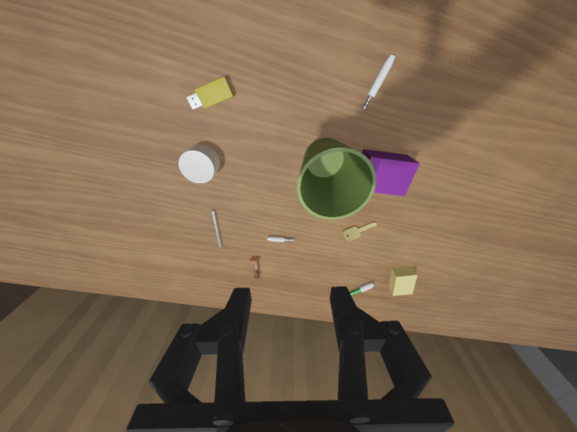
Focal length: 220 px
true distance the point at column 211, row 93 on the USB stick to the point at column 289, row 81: 7.9cm.
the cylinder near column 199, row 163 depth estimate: 24.2cm.
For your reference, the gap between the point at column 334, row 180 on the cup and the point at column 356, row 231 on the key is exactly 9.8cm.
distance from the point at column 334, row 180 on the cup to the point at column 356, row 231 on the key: 9.8cm.
